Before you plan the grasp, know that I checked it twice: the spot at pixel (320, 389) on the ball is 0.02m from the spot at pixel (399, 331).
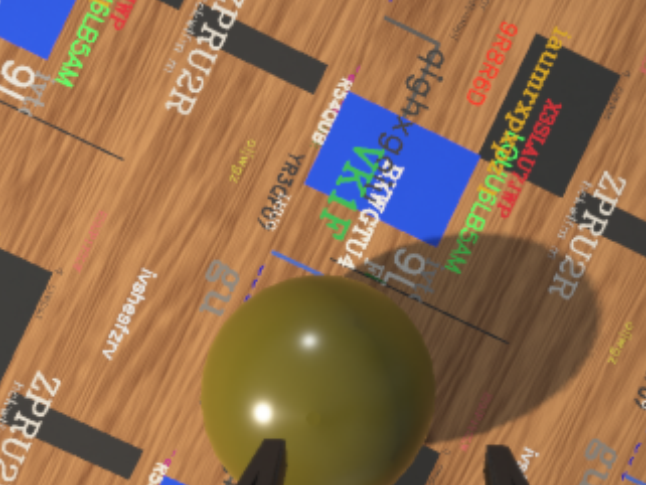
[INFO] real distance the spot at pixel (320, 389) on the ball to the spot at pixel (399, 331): 0.02m
